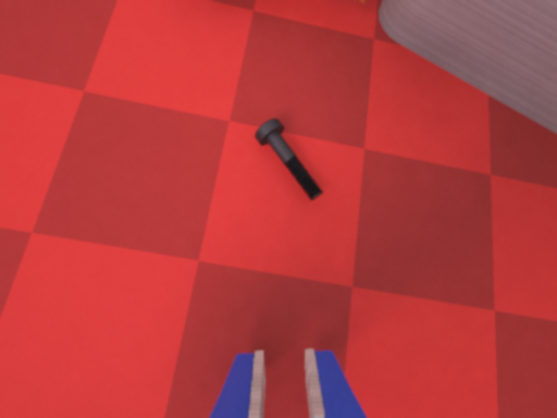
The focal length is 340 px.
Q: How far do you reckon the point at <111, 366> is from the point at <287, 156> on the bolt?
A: About 7.5 cm
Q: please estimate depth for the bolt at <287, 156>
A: About 10.4 cm
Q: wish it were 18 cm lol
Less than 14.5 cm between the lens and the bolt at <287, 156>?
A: Yes
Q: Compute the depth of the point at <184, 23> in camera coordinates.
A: About 12 cm
